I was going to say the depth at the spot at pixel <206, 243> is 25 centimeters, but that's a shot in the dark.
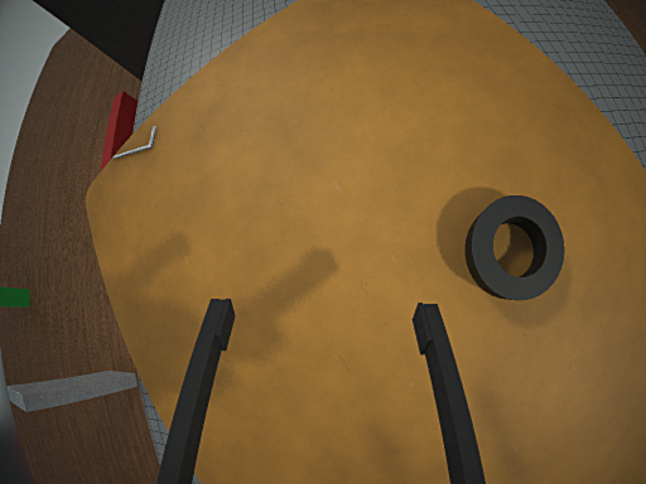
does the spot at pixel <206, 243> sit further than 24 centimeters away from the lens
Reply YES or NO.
NO
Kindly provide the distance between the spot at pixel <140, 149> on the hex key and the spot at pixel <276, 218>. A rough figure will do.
16 centimeters
